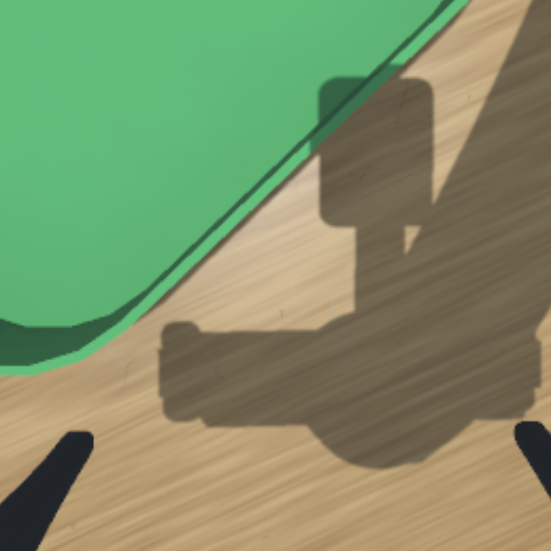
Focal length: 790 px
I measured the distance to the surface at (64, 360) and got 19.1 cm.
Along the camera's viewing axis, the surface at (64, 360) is 19.1 cm out.
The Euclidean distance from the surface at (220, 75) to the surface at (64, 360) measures 8.3 cm.
